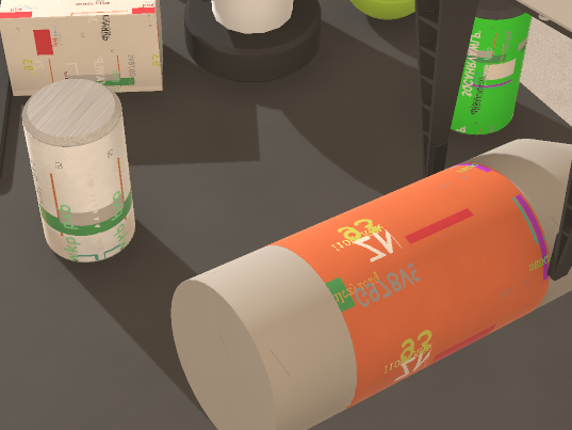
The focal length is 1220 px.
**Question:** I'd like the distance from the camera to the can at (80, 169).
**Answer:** approx. 31.4 in

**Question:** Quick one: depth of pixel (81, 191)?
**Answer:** approx. 32 in

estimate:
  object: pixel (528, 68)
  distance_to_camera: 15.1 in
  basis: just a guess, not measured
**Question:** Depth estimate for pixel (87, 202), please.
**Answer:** approx. 32.3 in

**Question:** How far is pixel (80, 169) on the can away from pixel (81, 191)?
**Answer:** approx. 0.8 in

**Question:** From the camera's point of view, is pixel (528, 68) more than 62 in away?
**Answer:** yes

